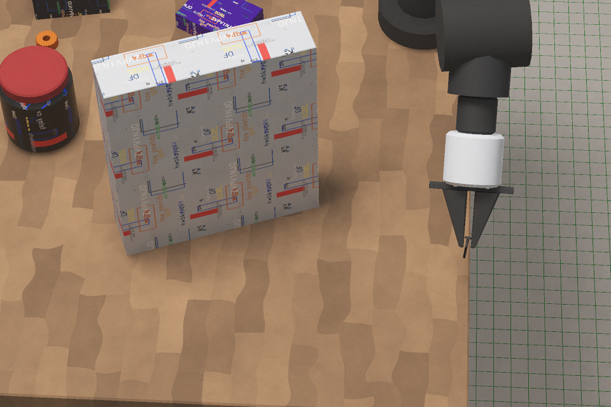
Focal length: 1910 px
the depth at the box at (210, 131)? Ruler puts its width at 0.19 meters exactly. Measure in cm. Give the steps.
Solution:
True size ≈ 19.0 cm (as stated)
Edge pixels: (106, 158), (317, 108)
Size in pixels = √((317 - 106)² + (158 - 108)²) = 217 px
Depth = focal length · true size / size in pixels = 1910 · 19.0 / 217 = 167.2 cm
